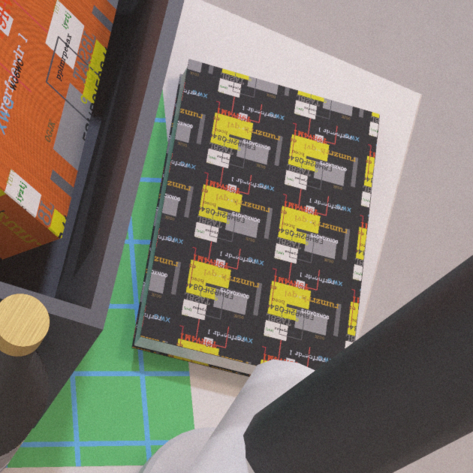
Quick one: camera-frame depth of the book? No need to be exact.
118 cm
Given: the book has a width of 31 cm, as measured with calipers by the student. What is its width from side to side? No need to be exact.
31 cm
